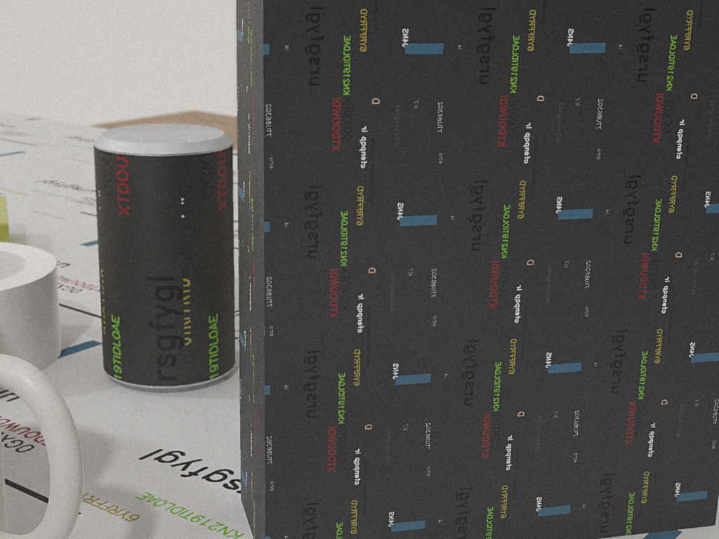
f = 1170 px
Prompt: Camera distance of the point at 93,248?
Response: 32.3 inches

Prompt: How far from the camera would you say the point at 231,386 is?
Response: 22.7 inches

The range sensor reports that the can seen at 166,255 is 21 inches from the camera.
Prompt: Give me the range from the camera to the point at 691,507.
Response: 17.1 inches

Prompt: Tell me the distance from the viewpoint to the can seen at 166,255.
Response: 21 inches

